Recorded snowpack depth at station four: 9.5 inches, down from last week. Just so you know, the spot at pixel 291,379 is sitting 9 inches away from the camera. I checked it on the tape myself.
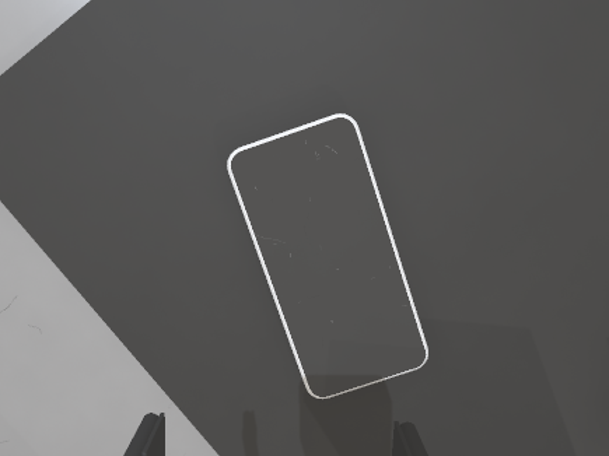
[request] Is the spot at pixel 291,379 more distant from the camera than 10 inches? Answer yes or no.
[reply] no
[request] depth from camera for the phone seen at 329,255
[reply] The camera sees the phone seen at 329,255 at a depth of 8 inches.
